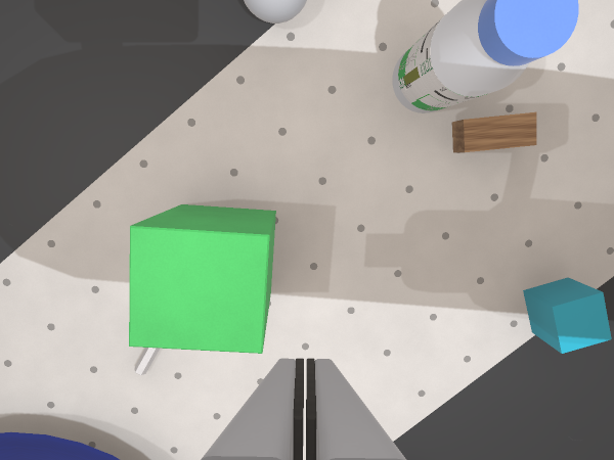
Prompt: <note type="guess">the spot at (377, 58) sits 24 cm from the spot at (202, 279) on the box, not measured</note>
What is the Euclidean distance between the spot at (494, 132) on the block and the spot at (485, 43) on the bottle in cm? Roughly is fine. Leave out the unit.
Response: 11

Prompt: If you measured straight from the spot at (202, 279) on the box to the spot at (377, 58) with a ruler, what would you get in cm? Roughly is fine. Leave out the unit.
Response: 18

